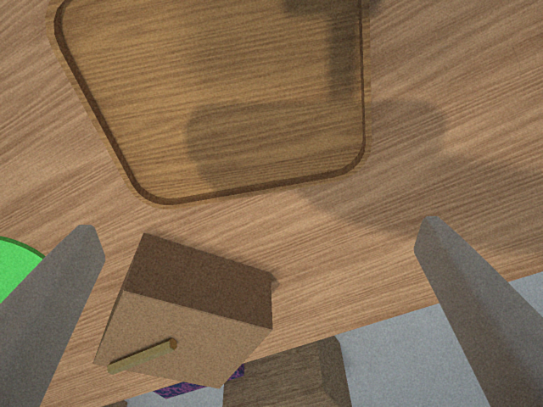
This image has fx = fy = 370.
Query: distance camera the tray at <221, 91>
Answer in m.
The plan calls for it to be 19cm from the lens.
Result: 0.214 m
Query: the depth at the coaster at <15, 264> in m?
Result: 0.297 m
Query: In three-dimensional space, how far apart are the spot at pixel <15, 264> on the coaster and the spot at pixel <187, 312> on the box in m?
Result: 0.156 m
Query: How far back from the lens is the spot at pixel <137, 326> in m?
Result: 0.267 m
